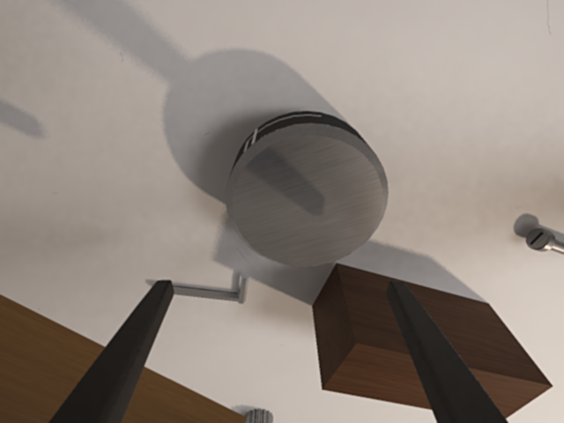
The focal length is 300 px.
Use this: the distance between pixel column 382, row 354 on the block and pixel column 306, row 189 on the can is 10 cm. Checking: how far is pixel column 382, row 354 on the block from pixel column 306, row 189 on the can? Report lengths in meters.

0.1

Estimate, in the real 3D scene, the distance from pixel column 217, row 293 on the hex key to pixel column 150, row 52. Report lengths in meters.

0.159

